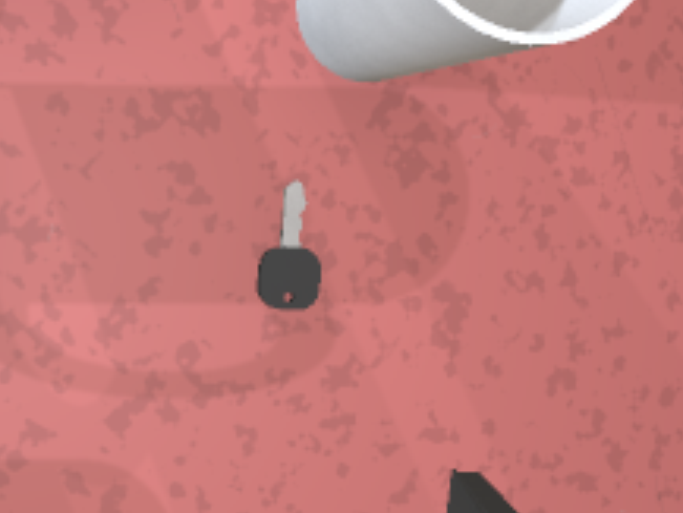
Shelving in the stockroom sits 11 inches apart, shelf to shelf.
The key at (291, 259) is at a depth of 11 inches.
